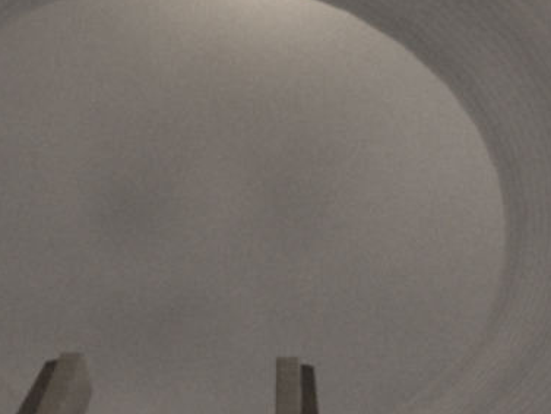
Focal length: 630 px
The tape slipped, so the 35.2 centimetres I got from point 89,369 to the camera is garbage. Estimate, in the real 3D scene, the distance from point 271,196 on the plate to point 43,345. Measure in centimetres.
7.9 centimetres.

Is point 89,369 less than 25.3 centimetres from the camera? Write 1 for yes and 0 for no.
1

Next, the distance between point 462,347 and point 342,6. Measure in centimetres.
9.7 centimetres.

